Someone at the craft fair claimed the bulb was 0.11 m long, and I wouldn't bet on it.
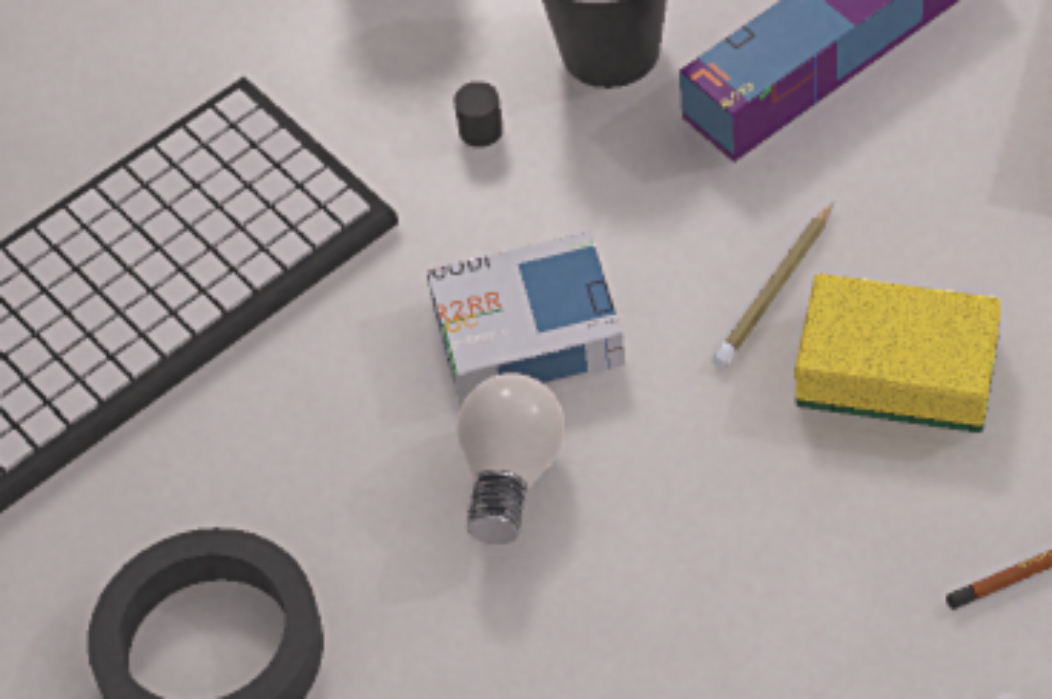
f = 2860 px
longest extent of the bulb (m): 0.08
